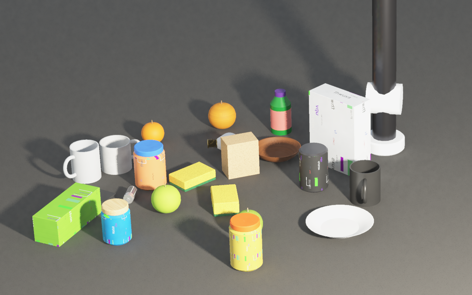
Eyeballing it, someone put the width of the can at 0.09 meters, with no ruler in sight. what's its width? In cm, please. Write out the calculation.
Depth ~ 415.6 cm
Edges: (299, 167), (327, 167)
Apparent size = 327 - 299 = 28 px
Focal length ~ 1640 px
True size = depth * apparent size / focal length = 415.6 * 28 / 1640 = 7.1 cm
